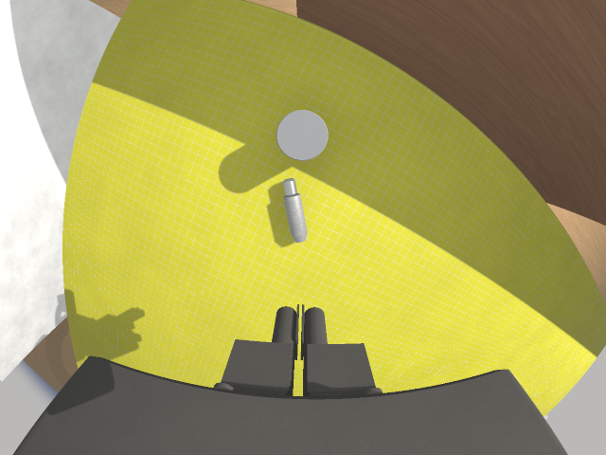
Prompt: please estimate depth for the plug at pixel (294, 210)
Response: approx. 21 cm

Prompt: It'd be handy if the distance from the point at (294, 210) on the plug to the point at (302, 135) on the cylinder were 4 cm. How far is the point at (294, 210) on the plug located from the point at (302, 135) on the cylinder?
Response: approx. 6 cm

